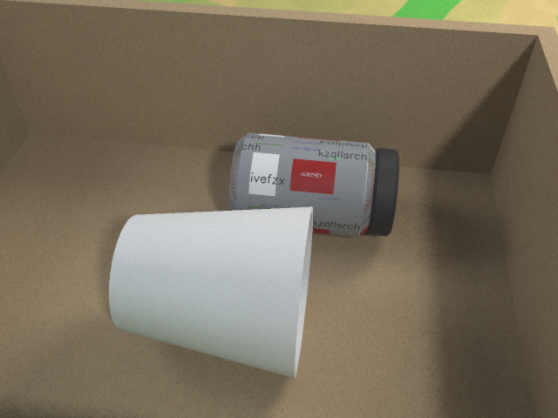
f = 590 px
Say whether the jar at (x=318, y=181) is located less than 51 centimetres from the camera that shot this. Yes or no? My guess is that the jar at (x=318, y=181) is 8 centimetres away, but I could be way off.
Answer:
Yes
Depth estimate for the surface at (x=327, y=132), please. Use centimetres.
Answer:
45
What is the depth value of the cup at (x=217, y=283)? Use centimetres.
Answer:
28
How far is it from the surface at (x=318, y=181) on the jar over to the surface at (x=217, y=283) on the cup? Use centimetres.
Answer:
11
